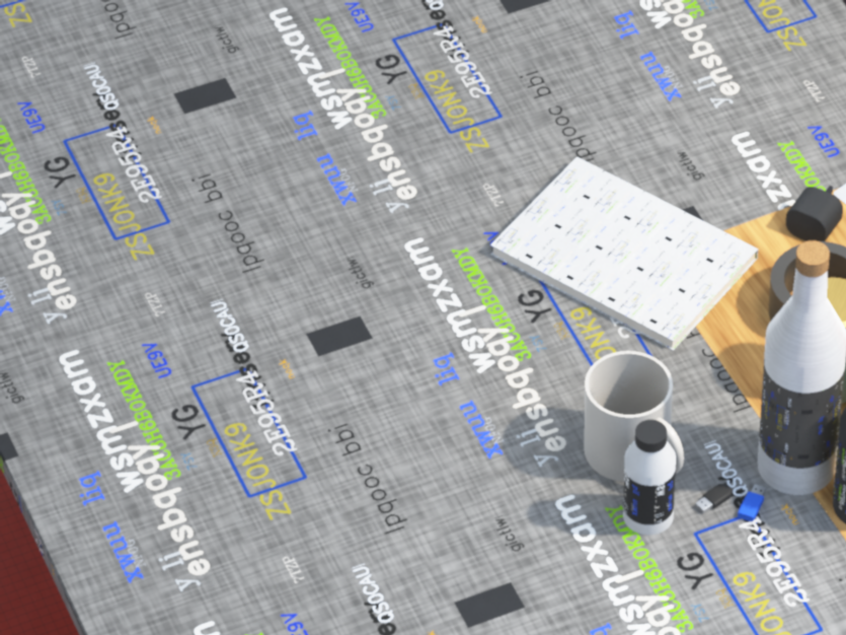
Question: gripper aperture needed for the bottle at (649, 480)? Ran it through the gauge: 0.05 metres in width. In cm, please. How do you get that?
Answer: Physical size = 5.0 cm, as given
Answer: 5.0 cm
